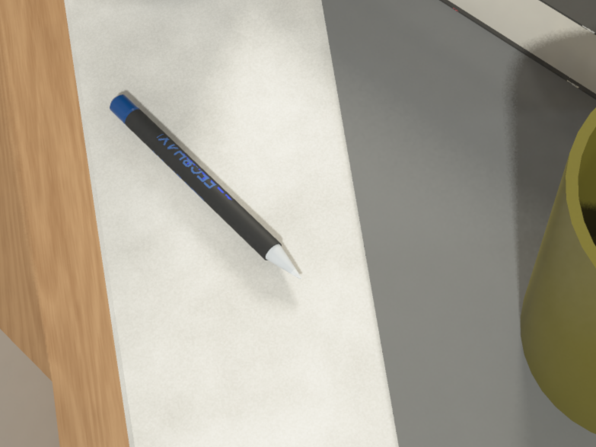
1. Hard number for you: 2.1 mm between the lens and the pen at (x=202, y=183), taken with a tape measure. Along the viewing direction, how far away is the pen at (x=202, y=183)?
Roughly 354 mm. The 2.1 mm figure must have the wrong number or unit.
